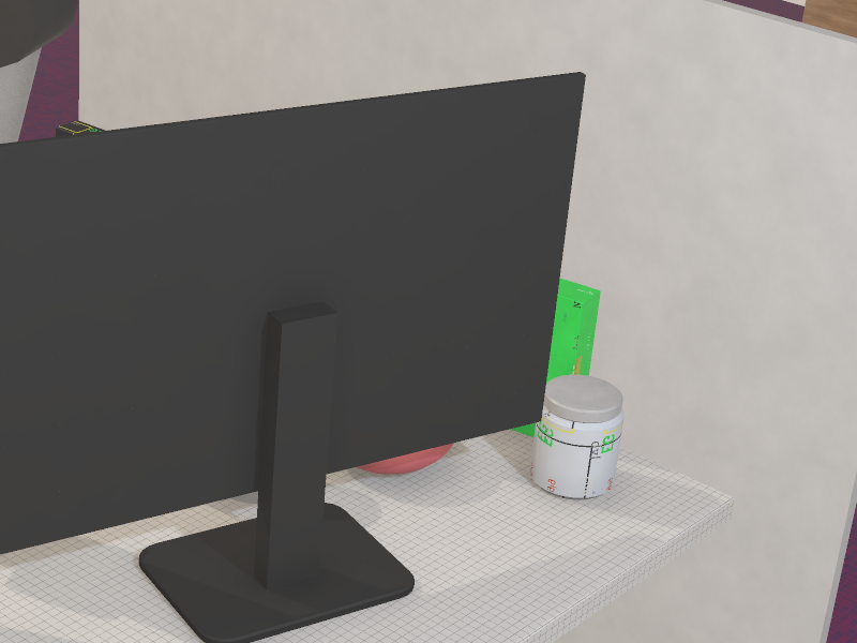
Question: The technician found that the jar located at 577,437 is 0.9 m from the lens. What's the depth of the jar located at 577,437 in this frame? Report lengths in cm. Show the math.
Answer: Depth ≈ 90.0 cm, as given
So the depth is 90.0 cm.
